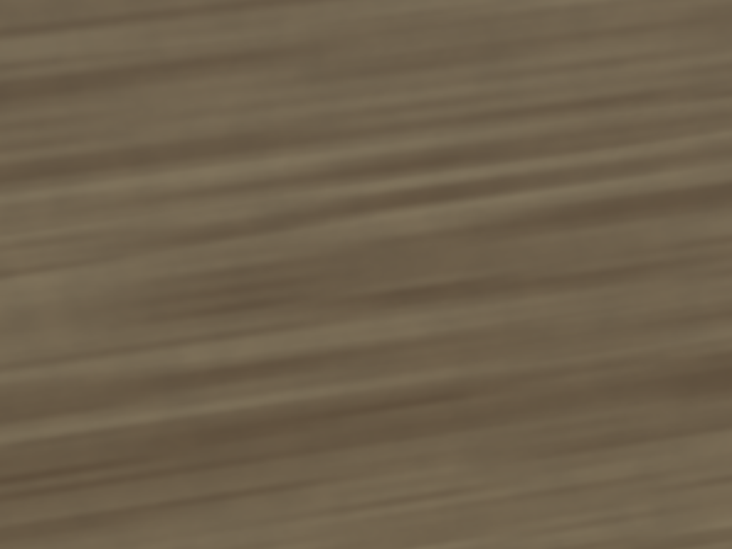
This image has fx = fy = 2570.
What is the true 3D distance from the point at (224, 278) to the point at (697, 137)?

33 mm.

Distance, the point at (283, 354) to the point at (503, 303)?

16 mm.

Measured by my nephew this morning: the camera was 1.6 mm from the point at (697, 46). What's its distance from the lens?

1.6 mm can't be right. It looks like about 167 mm.

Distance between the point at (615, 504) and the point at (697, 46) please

39 mm.

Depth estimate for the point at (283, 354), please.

175 mm.

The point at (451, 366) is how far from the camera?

179 mm.

